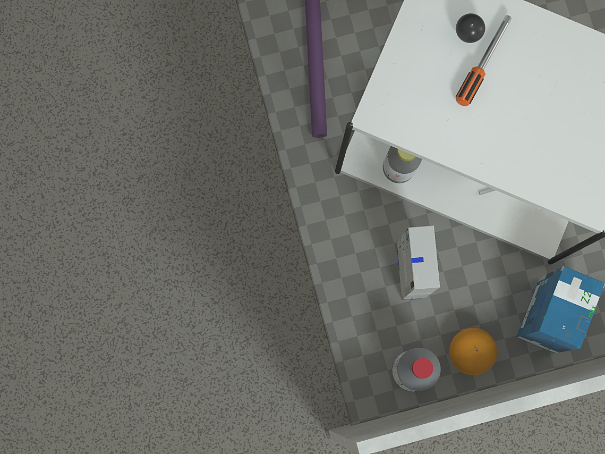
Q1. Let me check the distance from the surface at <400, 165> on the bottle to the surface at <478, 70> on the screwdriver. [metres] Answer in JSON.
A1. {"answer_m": 0.25}

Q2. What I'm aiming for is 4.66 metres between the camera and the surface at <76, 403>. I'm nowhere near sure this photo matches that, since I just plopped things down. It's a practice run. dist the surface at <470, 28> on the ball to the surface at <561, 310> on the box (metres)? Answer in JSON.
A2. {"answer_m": 0.44}

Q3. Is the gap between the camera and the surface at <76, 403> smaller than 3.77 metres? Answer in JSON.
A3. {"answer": true}

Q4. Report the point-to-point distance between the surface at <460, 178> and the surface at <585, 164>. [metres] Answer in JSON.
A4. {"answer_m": 0.33}

